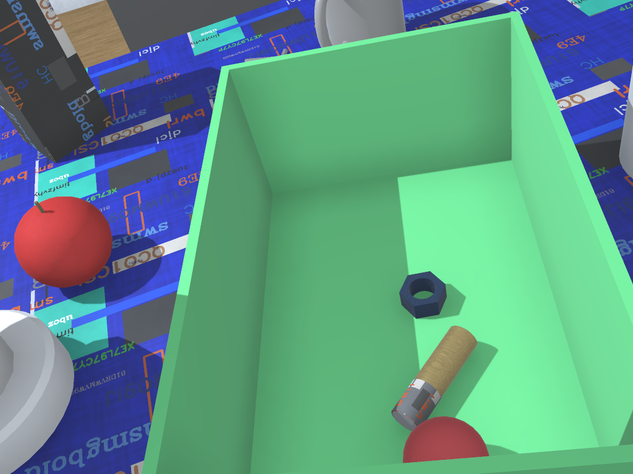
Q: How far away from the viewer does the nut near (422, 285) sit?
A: It's 428 millimetres away.
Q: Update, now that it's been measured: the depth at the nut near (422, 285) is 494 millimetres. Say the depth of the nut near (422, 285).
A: Based on your figure, 494 millimetres.
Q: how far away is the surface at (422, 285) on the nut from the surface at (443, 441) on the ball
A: Straight line: 151 millimetres.
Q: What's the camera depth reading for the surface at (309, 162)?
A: It's 586 millimetres away.
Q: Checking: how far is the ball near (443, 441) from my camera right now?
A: The camera is 364 millimetres from the ball near (443, 441).
